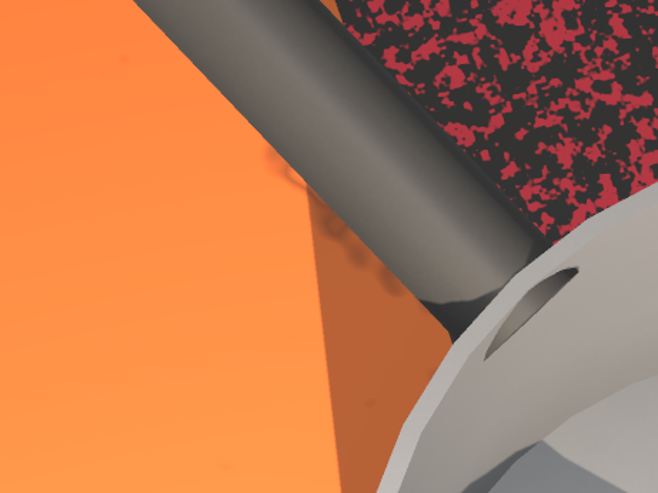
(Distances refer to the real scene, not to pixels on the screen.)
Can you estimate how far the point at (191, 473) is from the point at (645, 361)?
90 millimeters.
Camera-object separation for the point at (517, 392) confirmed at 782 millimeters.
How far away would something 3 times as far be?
2346 millimeters.
